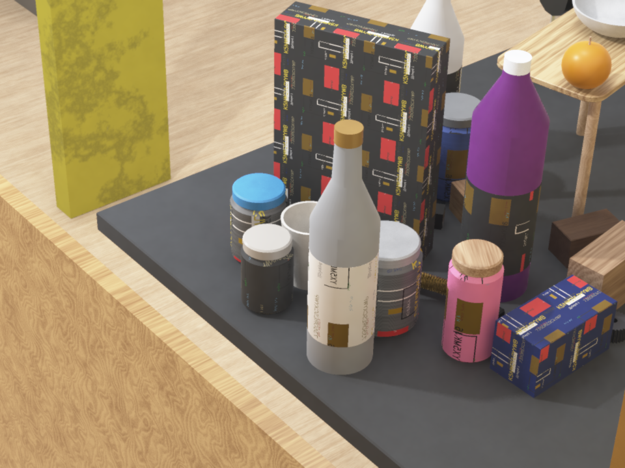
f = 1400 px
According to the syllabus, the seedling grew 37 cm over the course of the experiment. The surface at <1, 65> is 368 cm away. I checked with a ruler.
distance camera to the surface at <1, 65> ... 368 cm
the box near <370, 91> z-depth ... 163 cm
